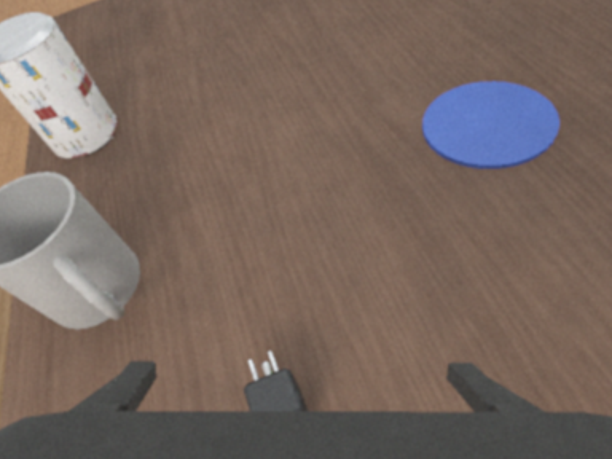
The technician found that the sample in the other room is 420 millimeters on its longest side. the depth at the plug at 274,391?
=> 210 millimeters
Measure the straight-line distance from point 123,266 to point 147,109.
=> 230 millimeters
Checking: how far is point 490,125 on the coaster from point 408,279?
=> 158 millimeters
